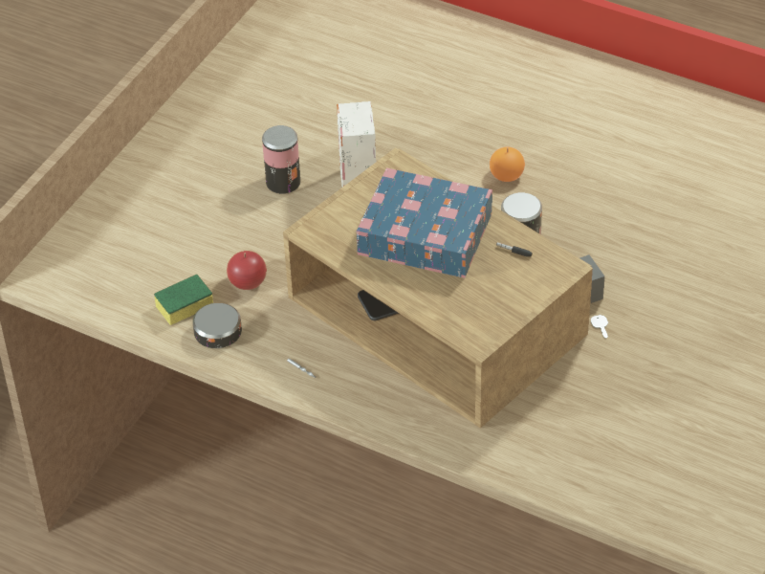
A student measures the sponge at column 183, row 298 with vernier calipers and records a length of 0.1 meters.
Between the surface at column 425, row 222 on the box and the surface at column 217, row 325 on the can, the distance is 0.4 meters.
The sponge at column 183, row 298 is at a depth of 3.9 meters.
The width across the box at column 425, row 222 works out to 0.2 meters.
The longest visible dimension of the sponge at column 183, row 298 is 0.1 meters.
